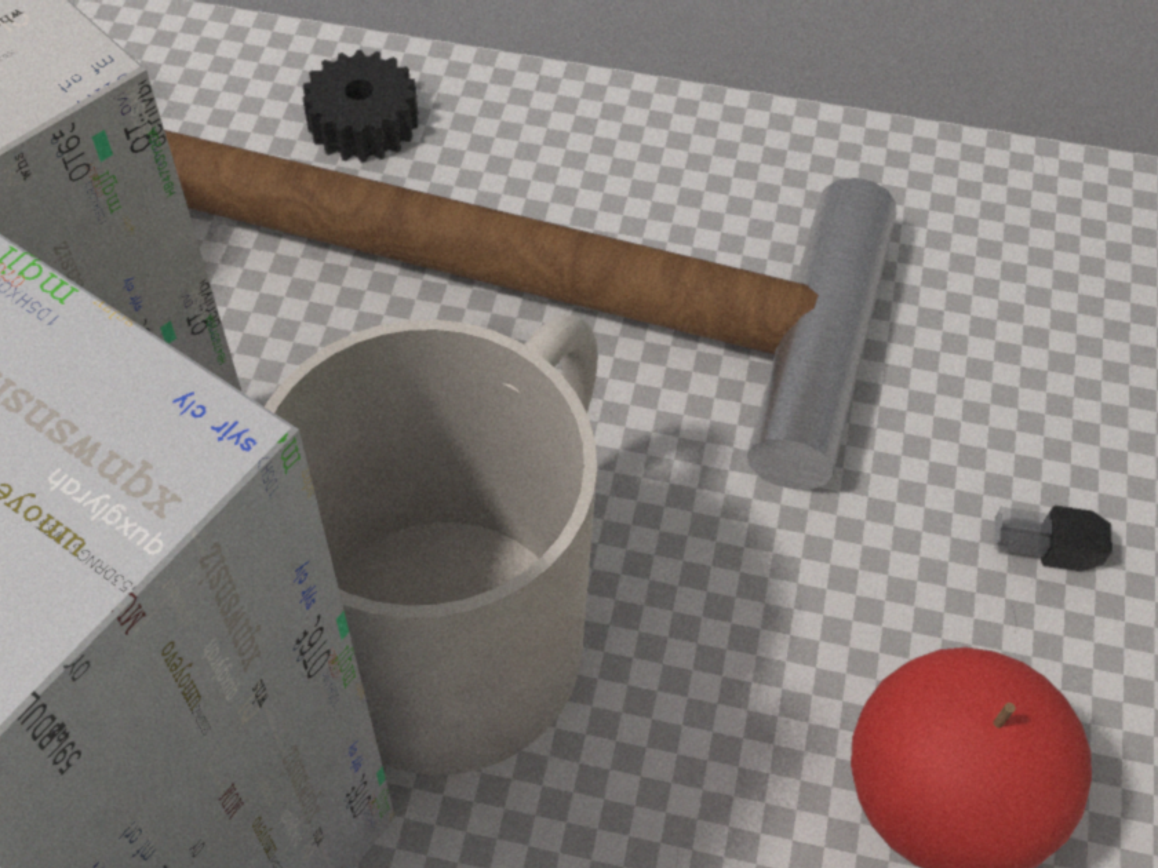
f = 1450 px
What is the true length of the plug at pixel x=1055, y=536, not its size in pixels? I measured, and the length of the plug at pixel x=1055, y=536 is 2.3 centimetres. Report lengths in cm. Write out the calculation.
True size = 2.3 cm (given)
There's nothing to calculate: the length is 2.3 cm.
